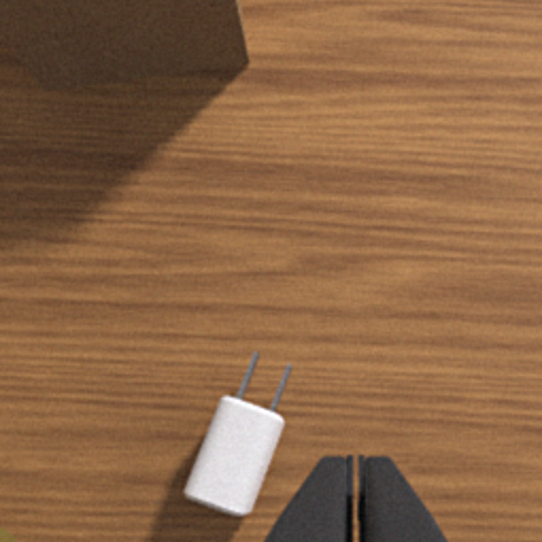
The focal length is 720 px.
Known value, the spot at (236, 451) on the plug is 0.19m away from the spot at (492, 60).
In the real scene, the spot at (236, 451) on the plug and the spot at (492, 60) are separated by 0.19m, point to point.
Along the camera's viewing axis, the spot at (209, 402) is 0.273m out.
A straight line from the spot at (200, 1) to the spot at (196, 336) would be 0.119m long.
